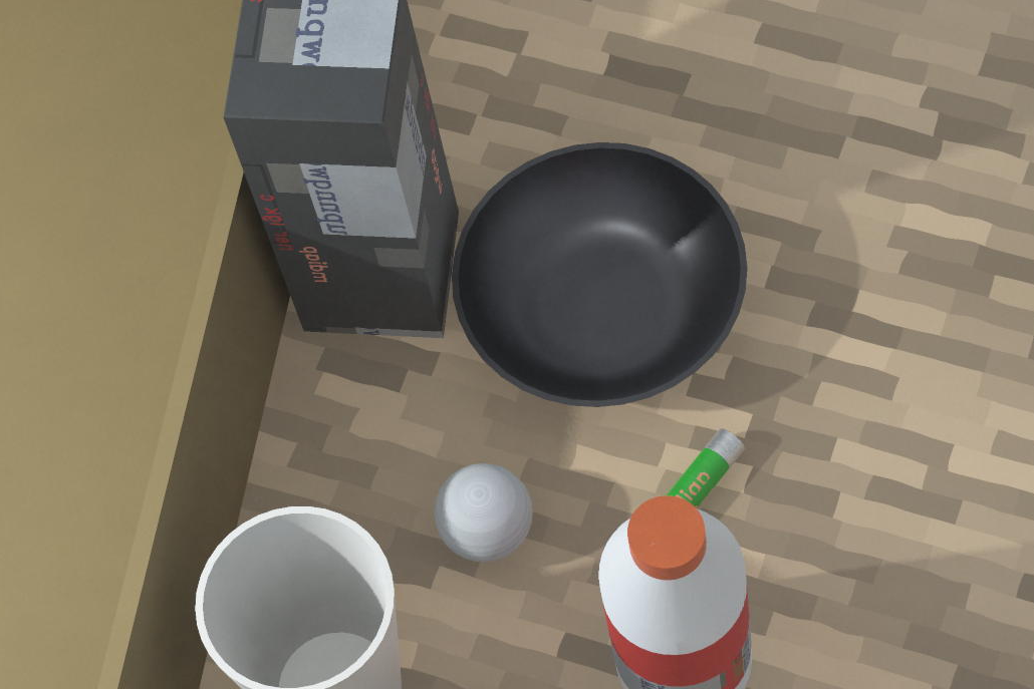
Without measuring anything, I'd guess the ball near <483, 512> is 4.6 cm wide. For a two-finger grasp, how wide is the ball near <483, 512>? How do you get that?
Distance from the camera ≈ 127.2 cm
Edge pixels: (448, 478), (517, 547)
Size in pixels = sqrt((517 - 448)^2 + (547 - 478)^2) = 98 px
Focal length ≈ 2950 px
Actual size = distance from the camera * size in pixels / focal length = 127.2 * 98 / 2950 = 4.2 cm
